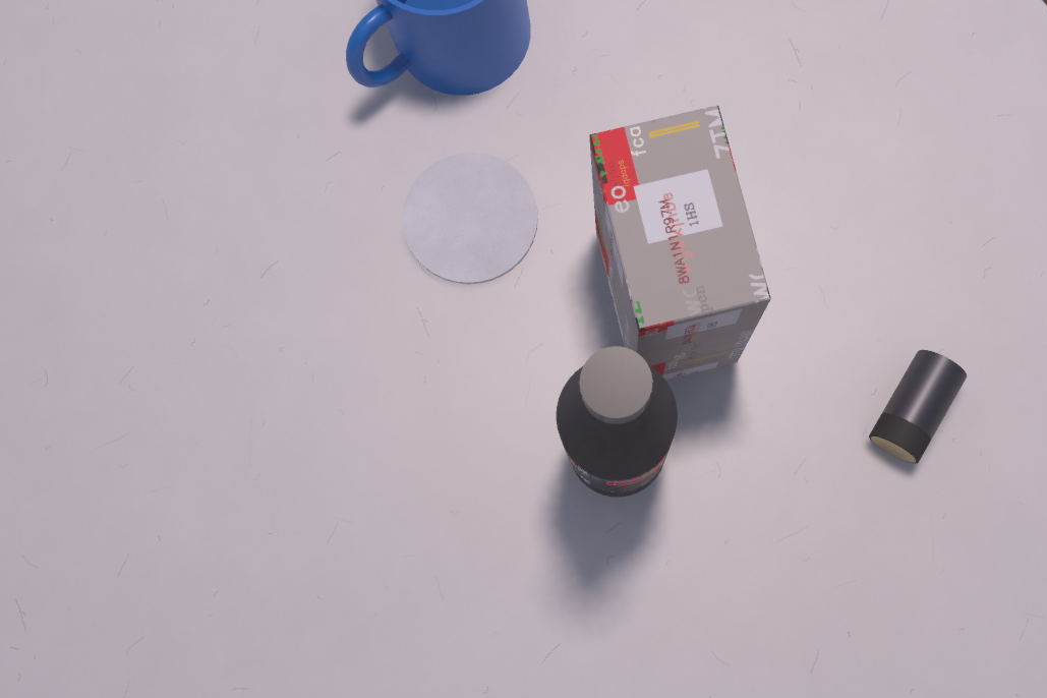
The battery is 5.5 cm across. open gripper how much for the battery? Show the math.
Actual size = 5.5 cm (as stated)
There's nothing to calculate: the width is 5.5 cm.
